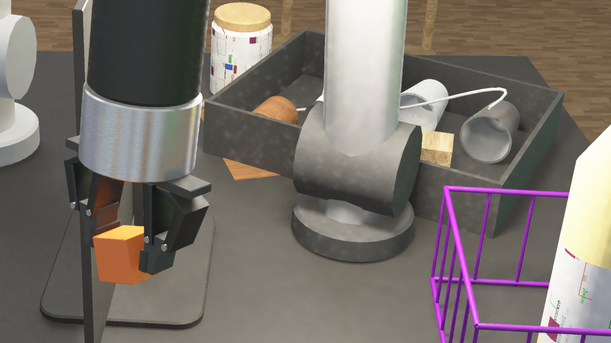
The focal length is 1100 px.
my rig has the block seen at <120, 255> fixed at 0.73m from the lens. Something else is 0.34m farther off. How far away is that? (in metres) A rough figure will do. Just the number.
1.07
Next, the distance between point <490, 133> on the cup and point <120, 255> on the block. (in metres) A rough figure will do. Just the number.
0.89
